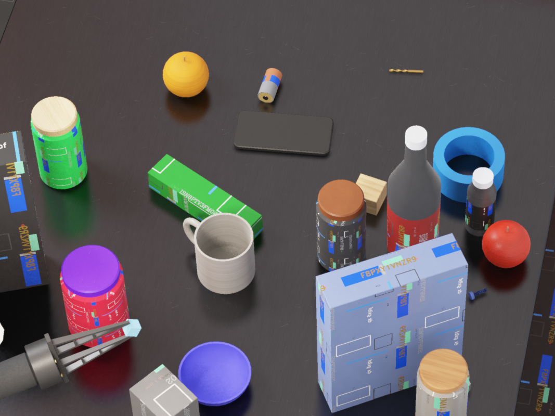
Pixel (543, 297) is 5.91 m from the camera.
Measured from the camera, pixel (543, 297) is 5.91 m away.
